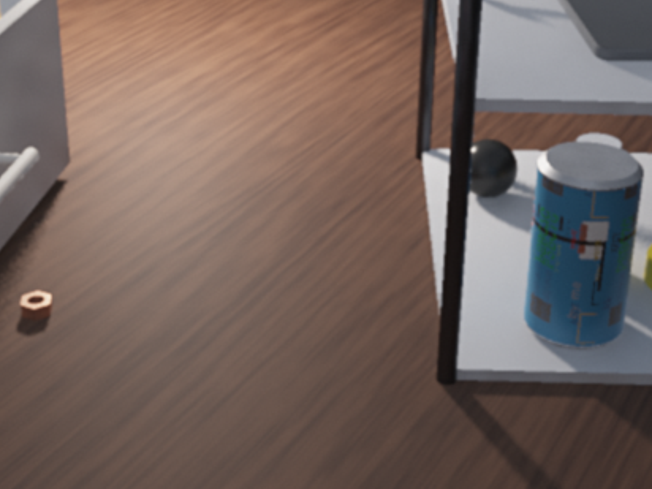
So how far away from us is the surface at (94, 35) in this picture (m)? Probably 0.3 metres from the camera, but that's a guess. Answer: 1.376
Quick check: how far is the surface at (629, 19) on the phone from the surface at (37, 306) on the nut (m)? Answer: 0.438
